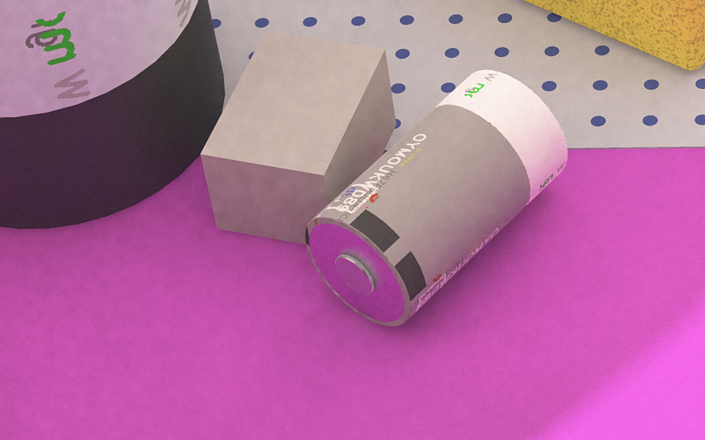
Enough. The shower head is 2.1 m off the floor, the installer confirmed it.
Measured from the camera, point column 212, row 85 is 0.7 m away.
